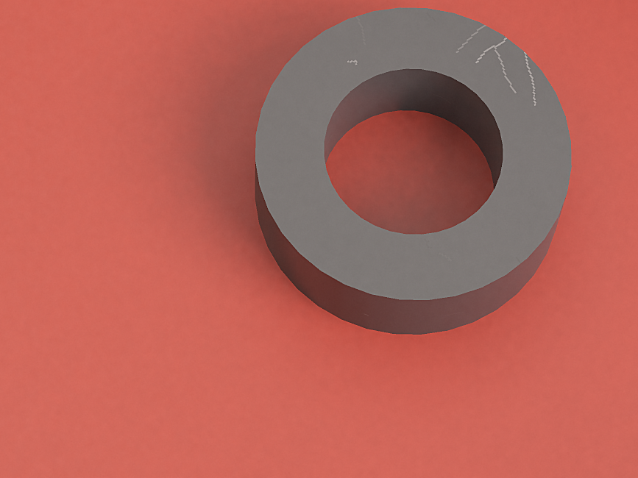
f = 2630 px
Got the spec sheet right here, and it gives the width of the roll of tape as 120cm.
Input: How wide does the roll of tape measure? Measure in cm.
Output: About 5.6cm, going by the photo. Is 120cm a typo?
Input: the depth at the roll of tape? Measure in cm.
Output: 47.8cm
